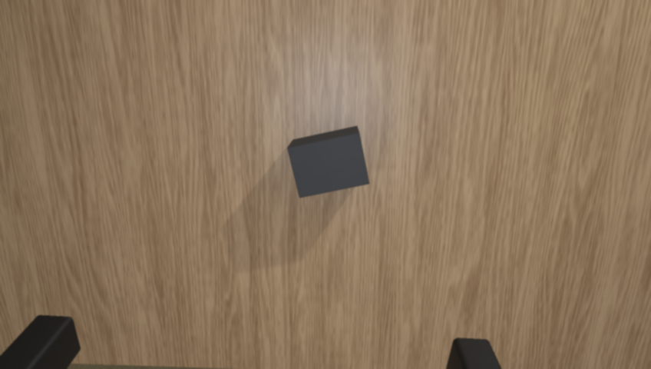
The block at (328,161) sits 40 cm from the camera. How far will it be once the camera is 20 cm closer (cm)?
20
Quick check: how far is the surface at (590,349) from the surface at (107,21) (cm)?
67.6
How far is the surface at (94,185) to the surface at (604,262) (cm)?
60.1
